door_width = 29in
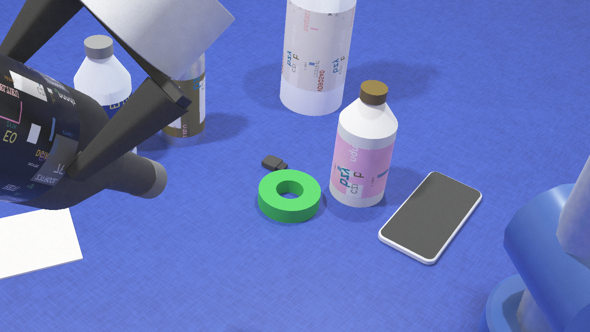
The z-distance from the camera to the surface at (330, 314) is 27.7in.
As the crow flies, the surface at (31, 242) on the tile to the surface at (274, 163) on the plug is 11.3in.
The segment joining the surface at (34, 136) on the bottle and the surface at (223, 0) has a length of 34.4in.
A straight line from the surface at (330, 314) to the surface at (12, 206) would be 14.5in long.
